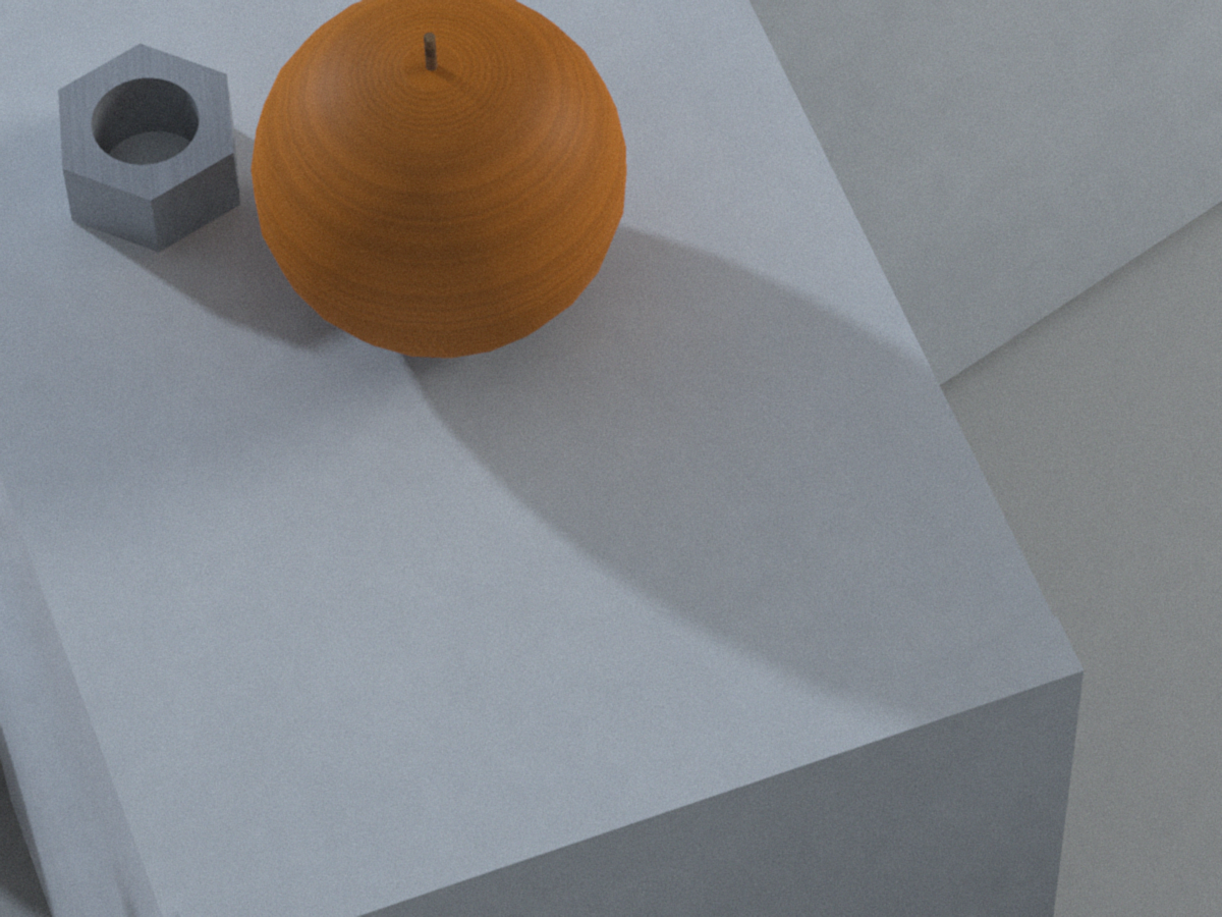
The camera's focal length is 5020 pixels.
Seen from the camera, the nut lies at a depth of 115cm.
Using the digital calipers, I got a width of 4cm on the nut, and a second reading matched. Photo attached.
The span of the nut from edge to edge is 4cm.
